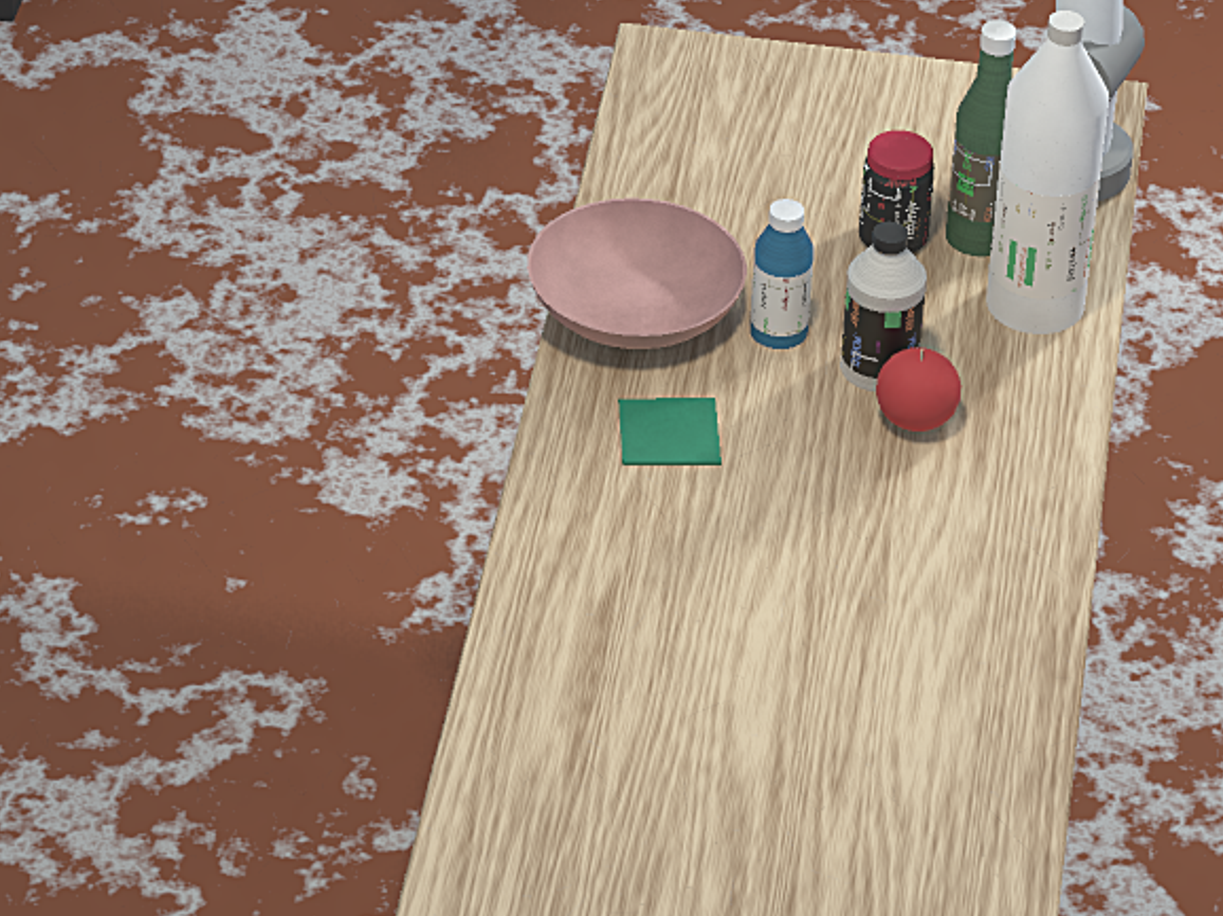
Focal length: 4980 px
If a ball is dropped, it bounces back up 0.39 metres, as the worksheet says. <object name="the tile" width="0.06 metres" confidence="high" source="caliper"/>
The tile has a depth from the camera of 3.07 metres.
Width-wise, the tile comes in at 0.06 metres.
